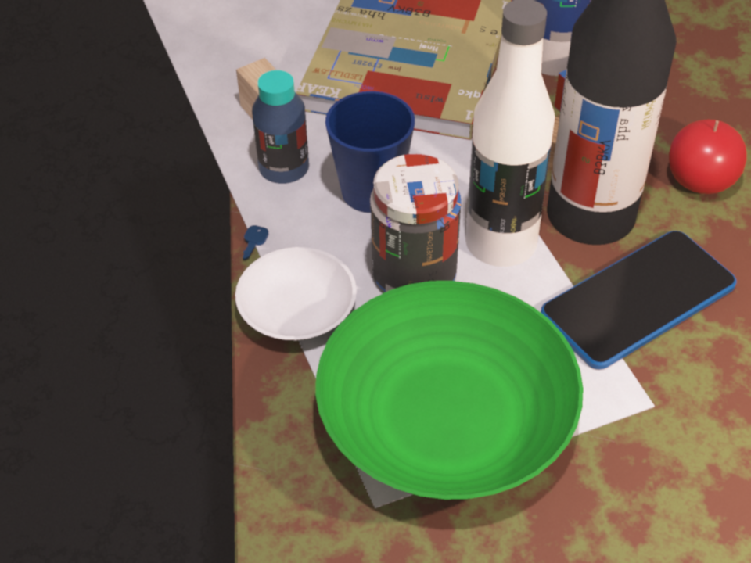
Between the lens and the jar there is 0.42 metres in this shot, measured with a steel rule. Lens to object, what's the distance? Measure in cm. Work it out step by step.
Distance from the camera ≈ 42.0 cm, as given
No estimate is needed, so the answer is 42.0 cm.
